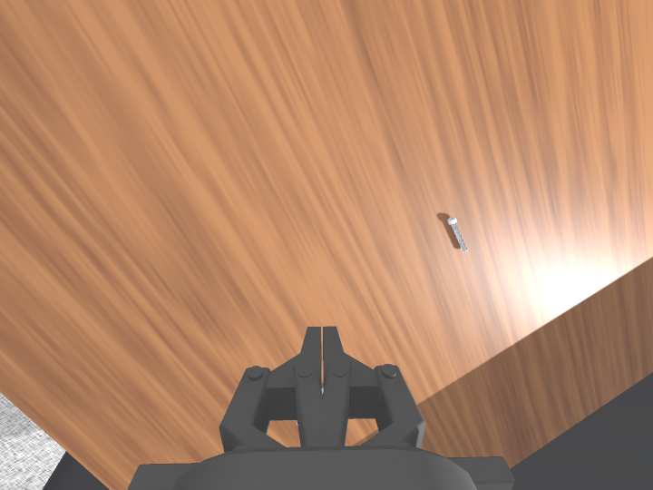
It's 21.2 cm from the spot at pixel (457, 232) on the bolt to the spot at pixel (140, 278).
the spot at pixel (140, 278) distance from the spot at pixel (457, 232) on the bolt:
21.2 cm.
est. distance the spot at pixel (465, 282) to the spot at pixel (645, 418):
52.2 cm.
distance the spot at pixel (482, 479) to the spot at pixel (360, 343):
16.7 cm.
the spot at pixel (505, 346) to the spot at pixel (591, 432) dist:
41.6 cm.
